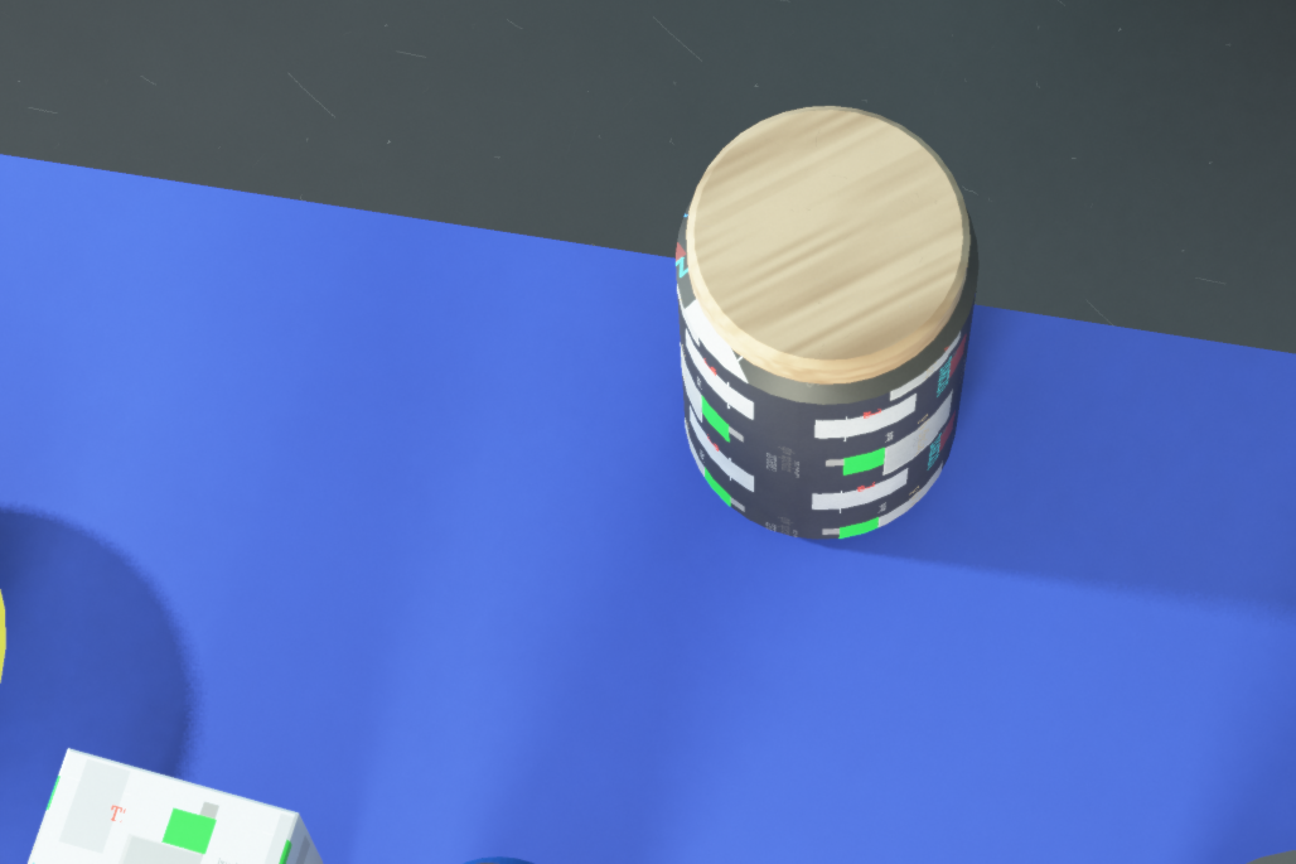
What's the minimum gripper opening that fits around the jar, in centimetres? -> 7.9
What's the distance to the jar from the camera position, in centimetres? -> 101.6
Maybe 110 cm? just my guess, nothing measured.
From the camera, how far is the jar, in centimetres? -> 101.6
